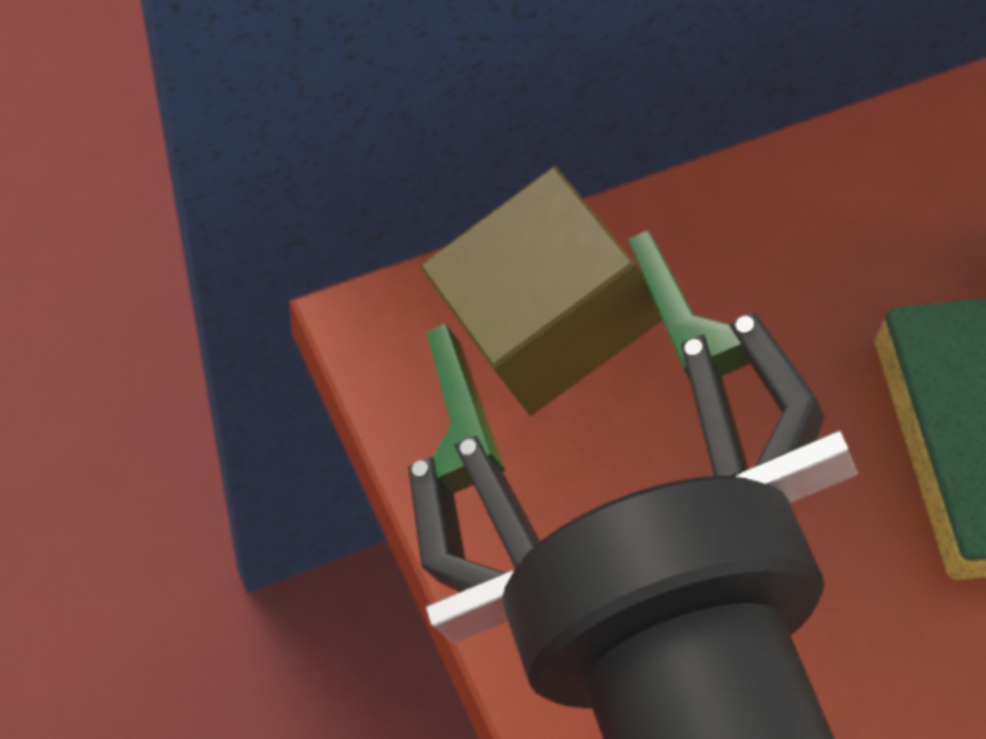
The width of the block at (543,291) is 1.9 in.
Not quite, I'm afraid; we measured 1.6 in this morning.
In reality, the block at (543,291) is 1.6 in wide.
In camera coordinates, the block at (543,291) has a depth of 16.2 in.
